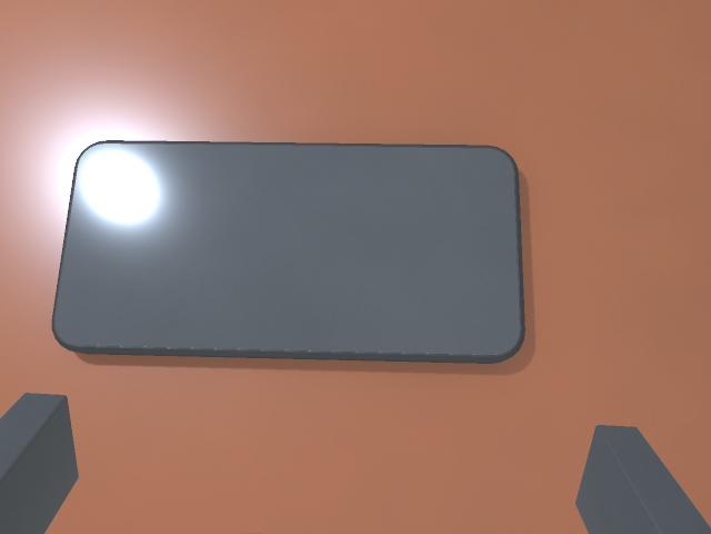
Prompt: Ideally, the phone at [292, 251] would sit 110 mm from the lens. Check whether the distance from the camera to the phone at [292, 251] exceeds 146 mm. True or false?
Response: True.

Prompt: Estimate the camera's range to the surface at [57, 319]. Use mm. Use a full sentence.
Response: The distance between the lens and the surface at [57, 319] is 181 mm.

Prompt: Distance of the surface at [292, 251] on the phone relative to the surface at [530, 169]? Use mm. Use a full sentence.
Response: In the real scene, the surface at [292, 251] on the phone and the surface at [530, 169] are separated by 83 mm, point to point.

